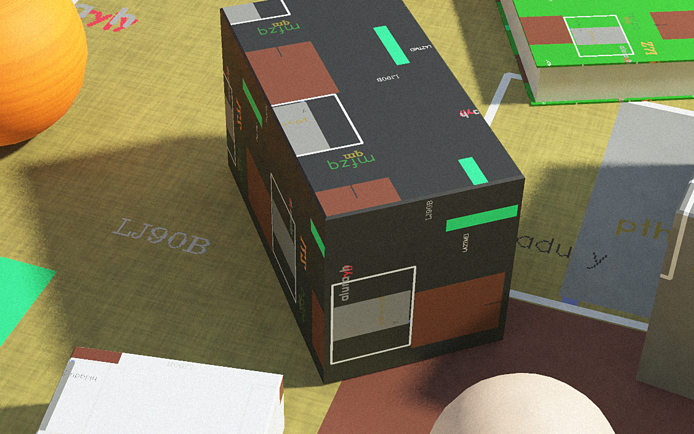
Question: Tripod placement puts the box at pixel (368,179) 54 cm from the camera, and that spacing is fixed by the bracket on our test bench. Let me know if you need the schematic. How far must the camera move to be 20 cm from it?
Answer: 34 cm.

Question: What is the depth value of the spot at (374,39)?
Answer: 61.7 cm.

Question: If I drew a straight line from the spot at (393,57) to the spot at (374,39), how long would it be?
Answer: 1.6 cm.

